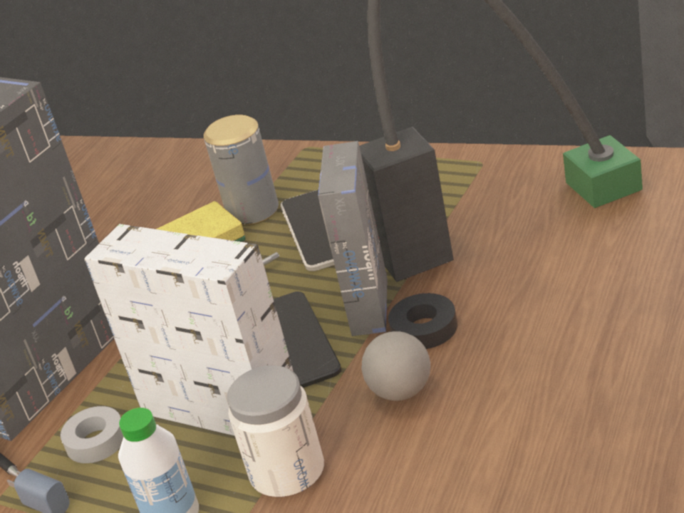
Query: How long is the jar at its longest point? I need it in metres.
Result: I'd put the jar at 0.119 m.
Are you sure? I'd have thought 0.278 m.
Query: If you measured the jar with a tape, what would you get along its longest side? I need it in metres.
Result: 0.119 m, roughly.
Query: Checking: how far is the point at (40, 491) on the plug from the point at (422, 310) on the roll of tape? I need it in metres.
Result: Roughly 0.426 m in a straight line.
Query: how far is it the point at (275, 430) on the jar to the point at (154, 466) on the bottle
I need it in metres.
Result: Estimated: 0.11 m.
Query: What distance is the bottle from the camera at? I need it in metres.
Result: Approximately 1.104 m.
